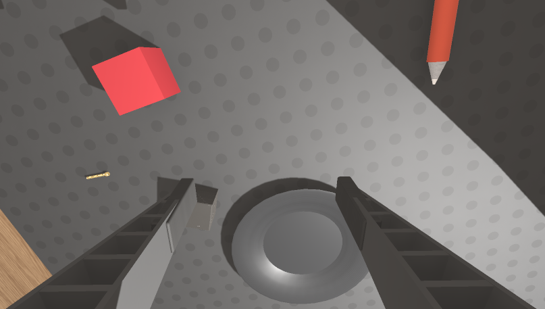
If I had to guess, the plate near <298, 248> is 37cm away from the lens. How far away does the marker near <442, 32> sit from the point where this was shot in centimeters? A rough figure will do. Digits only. 23
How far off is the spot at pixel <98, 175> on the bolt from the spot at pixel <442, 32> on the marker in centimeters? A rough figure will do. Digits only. 38
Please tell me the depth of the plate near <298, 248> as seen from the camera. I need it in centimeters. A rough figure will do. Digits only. 33
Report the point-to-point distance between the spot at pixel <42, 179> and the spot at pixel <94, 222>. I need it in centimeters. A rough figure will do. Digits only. 8
